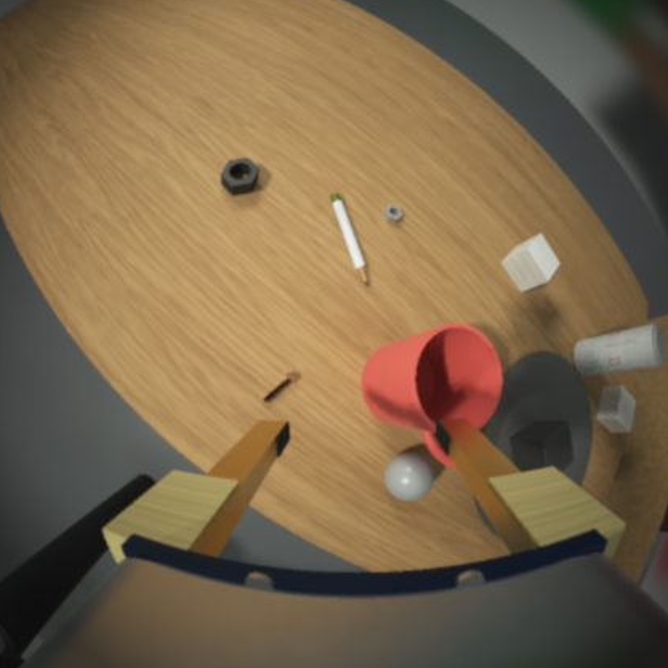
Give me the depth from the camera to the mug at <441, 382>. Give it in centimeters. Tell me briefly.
It's 27 cm away.

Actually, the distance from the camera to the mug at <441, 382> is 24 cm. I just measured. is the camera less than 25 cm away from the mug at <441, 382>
yes

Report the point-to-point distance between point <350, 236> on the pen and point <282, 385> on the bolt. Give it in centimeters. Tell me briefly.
13 cm

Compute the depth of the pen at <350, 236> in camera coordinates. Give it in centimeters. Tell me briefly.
Depth: 24.8 cm.

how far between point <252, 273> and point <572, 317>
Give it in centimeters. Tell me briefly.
It comes to 37.9 cm.

